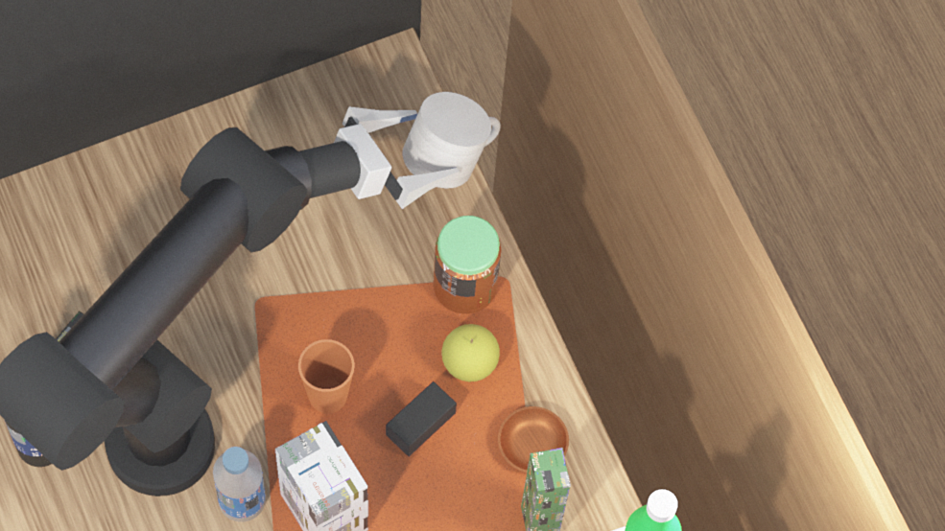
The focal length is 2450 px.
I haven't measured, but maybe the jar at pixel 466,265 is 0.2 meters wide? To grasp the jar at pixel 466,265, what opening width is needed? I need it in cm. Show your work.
Distance from the camera ≈ 297.2 cm
Opposite edges: (434, 261), (499, 268)
Apparent size = √((499 − 434)² + (268 − 261)²) = 65 px
Physical size = distance from the camera × apparent size ÷ focal length = 297.2 × 65 ÷ 2450 = 7.9 cm
